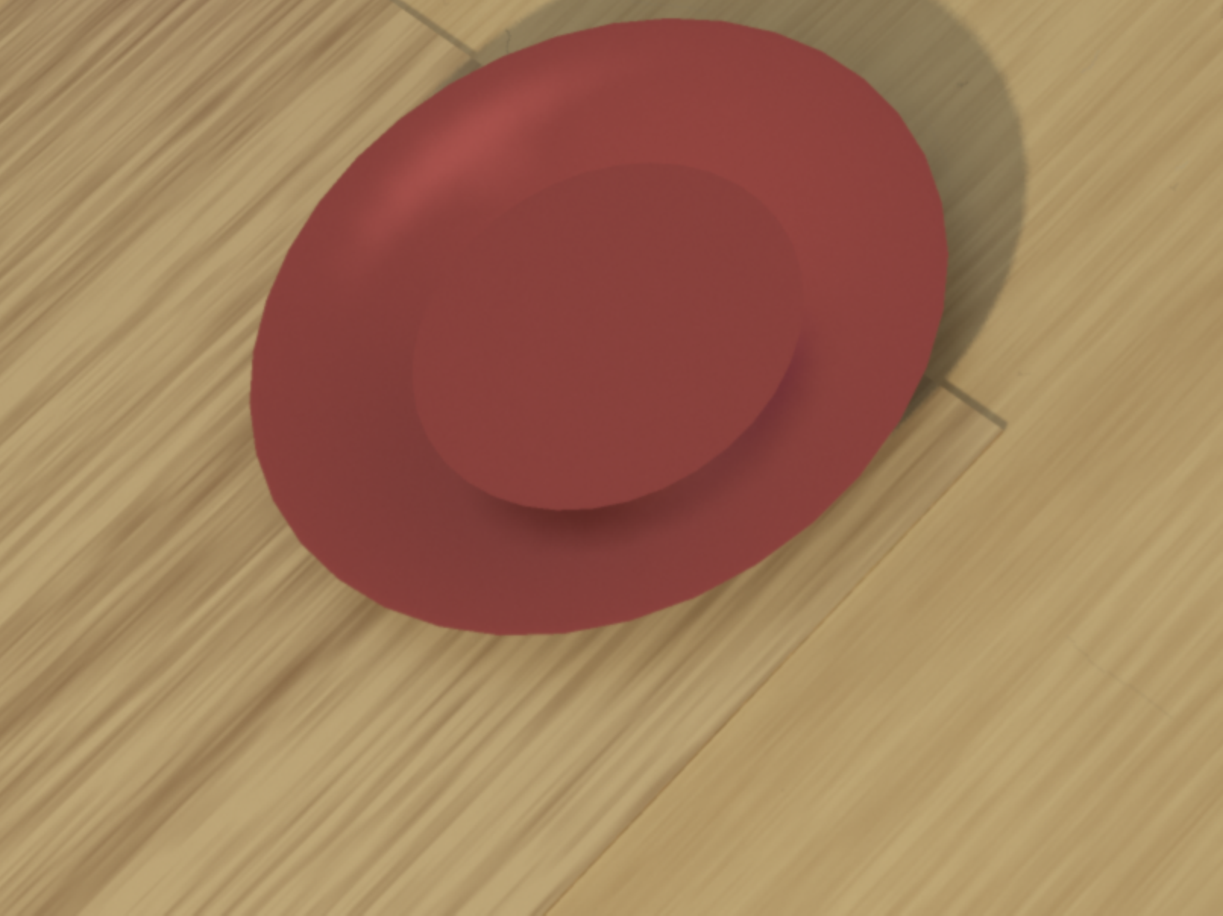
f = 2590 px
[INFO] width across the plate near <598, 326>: 19.5 cm
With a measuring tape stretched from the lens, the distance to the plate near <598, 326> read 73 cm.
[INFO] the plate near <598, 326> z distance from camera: 73 cm
